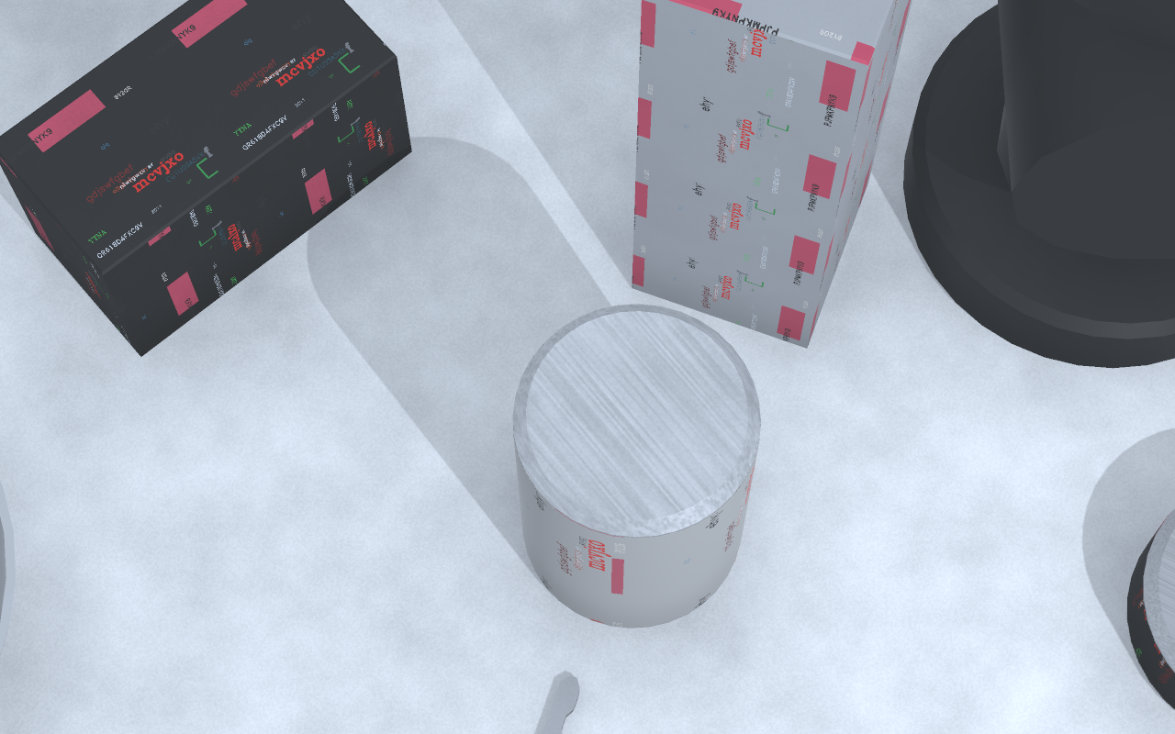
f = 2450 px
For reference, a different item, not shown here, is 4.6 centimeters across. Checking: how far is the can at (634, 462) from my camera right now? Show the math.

Real span ~ 7.1 cm
Opposite edges: (517, 472), (755, 458)
Span in the image = sqrt((755 - 517)**2 + (472 - 458)**2) = 238 px
Depth = focal length * real span / span in the image = 2450 * 7.1 / 238 = 73.1 cm
